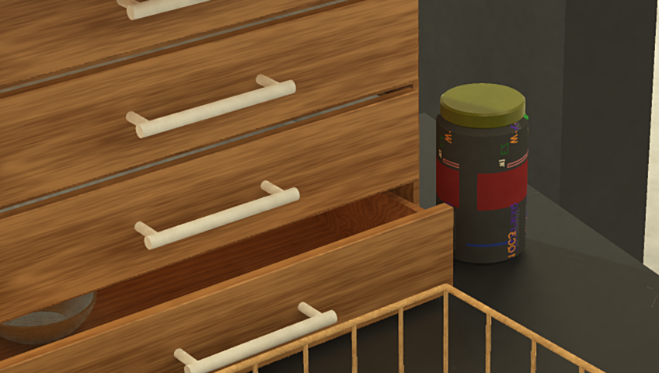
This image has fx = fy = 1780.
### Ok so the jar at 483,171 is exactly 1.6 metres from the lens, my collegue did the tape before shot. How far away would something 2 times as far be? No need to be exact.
That would be 3.2 metres.

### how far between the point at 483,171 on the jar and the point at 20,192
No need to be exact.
It comes to 0.5 metres.

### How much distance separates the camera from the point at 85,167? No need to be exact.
1.4 metres from the camera.

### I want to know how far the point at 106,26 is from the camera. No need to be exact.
The camera is 1.3 metres from the point at 106,26.

